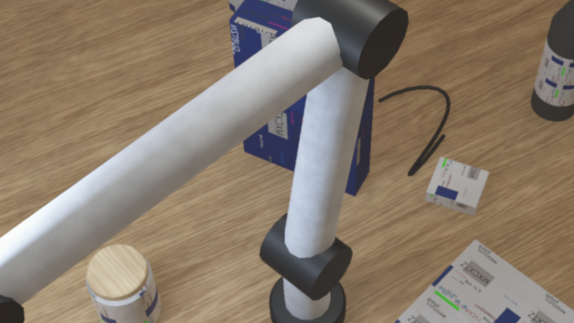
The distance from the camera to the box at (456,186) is 148.5 cm.
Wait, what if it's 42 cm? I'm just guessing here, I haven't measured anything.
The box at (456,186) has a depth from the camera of 148.5 cm.
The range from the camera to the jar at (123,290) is 129.3 cm.
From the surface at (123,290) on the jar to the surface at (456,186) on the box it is 53.1 cm.
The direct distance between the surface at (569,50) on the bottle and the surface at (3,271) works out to 91.3 cm.
